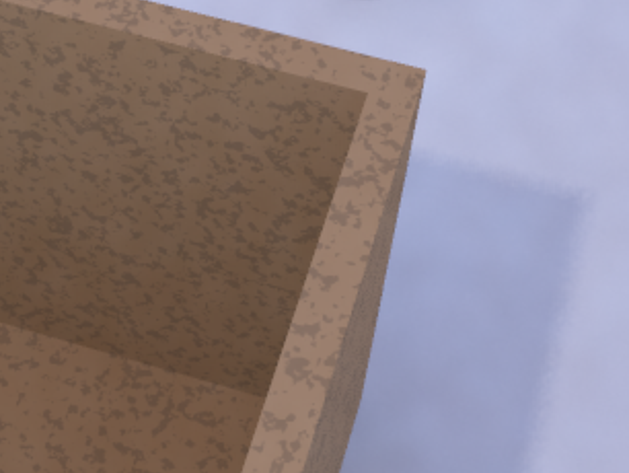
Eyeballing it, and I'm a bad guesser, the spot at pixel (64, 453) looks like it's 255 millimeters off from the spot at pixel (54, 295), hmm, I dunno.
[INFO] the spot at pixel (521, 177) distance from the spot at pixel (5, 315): 142 millimeters
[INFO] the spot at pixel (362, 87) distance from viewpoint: 327 millimeters
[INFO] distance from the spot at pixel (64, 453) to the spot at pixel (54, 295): 37 millimeters
